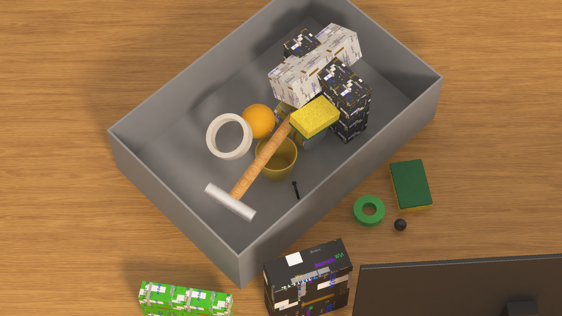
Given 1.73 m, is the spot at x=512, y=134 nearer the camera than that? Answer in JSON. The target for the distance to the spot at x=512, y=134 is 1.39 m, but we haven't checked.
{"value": false}
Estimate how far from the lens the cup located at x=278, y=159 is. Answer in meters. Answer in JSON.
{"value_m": 2.41}
